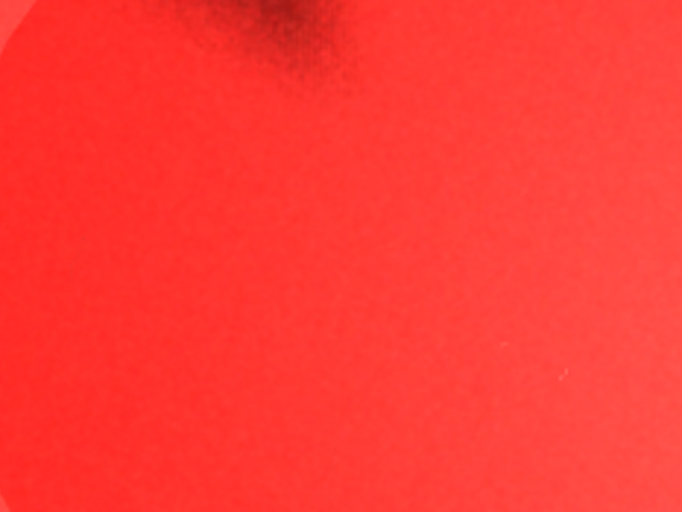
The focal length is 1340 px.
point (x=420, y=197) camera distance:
7.8 in
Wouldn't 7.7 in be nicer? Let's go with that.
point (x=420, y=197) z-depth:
7.8 in
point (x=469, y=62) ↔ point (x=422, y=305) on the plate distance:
1.5 in
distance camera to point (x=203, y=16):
7.5 in
